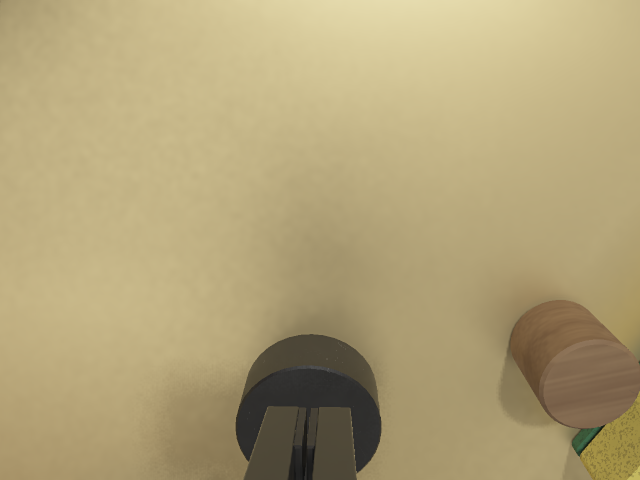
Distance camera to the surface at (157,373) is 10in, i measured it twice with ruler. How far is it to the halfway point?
5in

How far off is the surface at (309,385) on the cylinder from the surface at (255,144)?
3.9in

